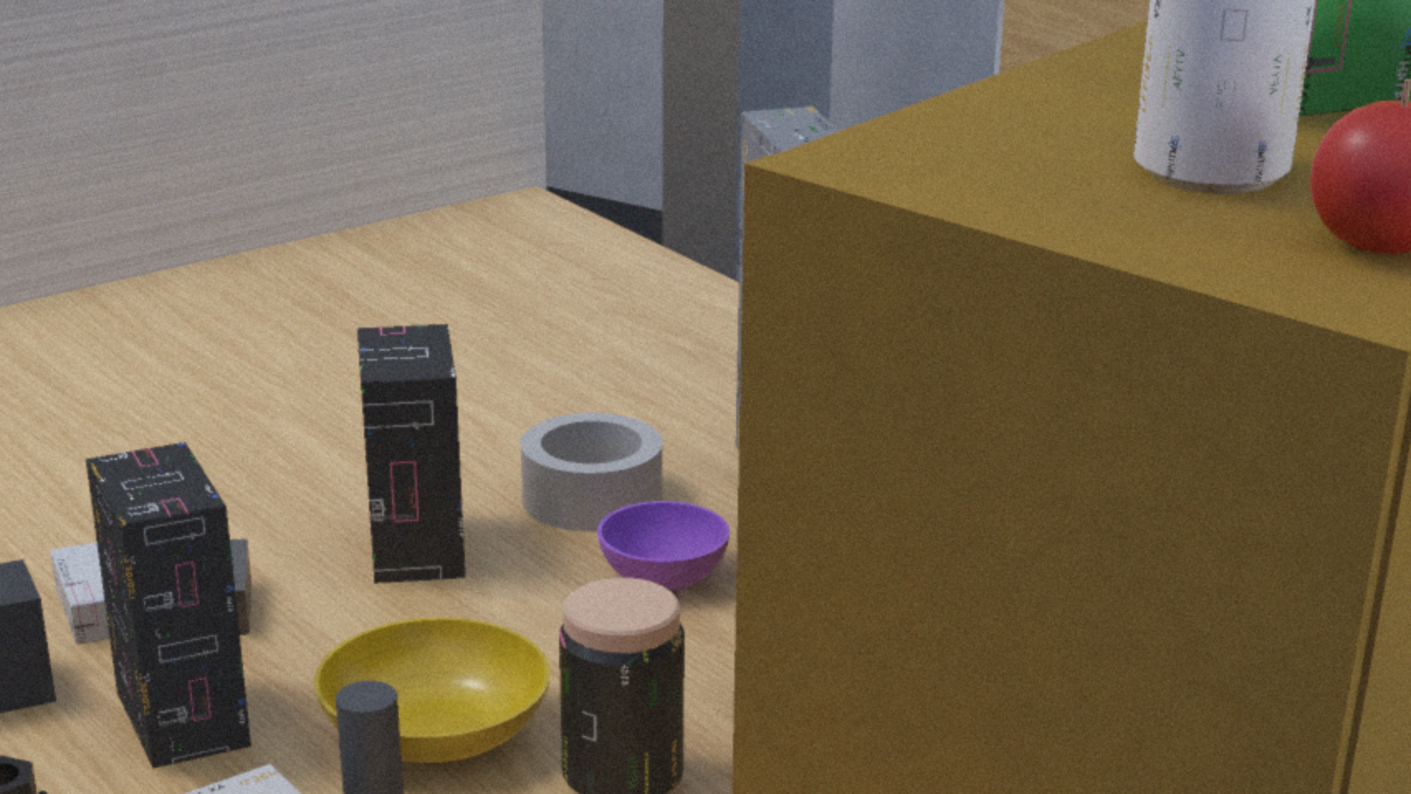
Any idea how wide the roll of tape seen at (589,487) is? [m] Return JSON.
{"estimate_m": 0.1}
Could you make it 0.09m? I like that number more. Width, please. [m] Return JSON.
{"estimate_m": 0.1}
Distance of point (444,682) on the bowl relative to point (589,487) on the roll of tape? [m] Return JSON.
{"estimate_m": 0.25}
